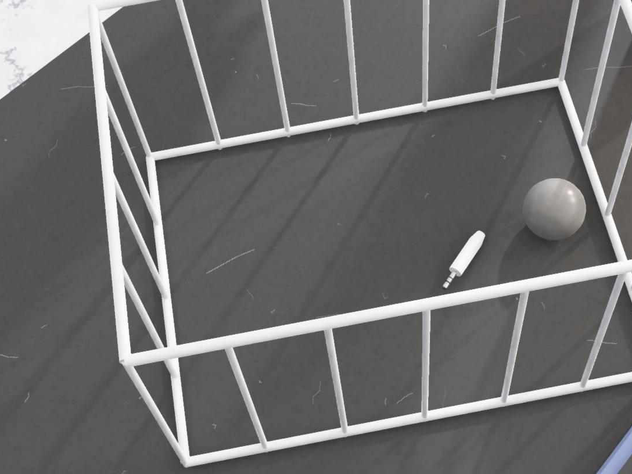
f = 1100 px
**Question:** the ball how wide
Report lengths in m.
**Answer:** Maybe 0.039 meters.

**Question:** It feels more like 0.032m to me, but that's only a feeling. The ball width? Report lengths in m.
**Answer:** Somewhere near 0.039 meters.

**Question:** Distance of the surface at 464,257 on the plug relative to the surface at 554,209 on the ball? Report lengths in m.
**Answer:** About 0.065 meters apart.

